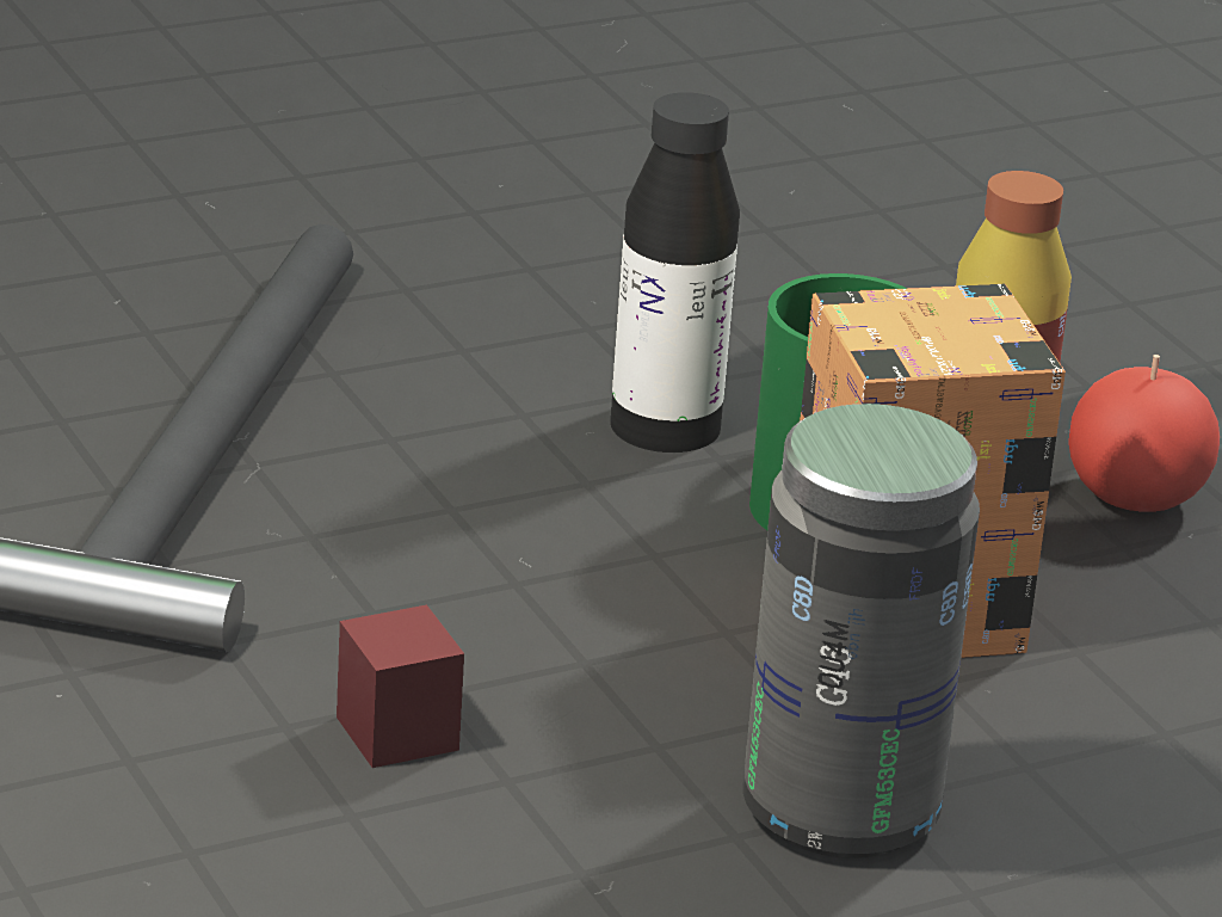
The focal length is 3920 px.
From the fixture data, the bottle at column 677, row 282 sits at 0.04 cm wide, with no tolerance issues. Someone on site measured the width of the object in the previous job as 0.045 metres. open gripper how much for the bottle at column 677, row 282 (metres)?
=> Roughly 0.04 metres. The 0.04 cm figure must have the wrong number or unit.
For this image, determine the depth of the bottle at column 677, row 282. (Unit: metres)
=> The bottle at column 677, row 282 sits about 1.56 metres away.
